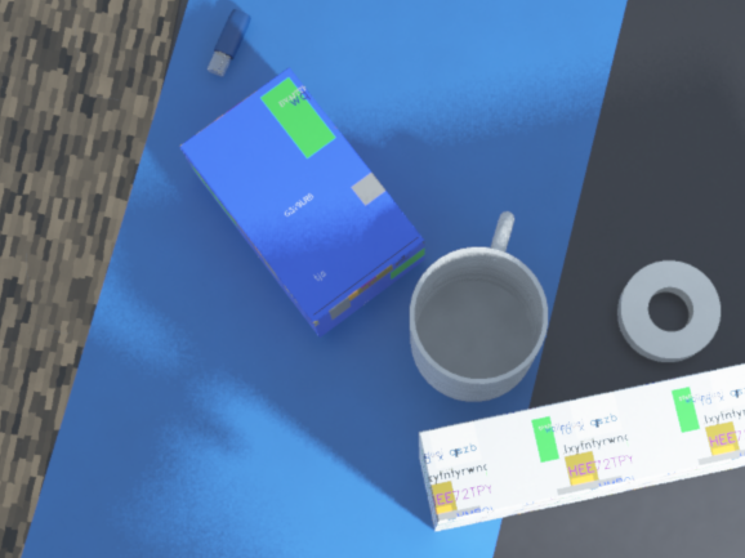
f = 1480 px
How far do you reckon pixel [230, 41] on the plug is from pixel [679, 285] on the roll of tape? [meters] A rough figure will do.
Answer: Close to 0.37 meters.
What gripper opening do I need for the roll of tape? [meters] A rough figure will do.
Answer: It's about 0.07 meters across.
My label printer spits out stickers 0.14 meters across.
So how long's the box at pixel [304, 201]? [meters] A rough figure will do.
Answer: Maybe 0.16 meters.
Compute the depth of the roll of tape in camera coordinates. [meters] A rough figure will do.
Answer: Maybe 1.04 meters.
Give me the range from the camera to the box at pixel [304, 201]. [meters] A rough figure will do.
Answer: Maybe 1.01 meters.
